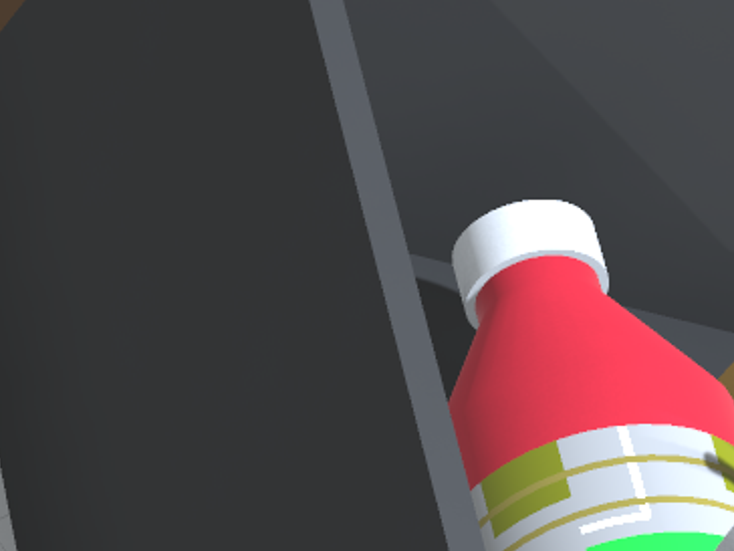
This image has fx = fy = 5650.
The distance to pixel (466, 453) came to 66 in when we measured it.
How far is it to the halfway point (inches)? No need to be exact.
33 in
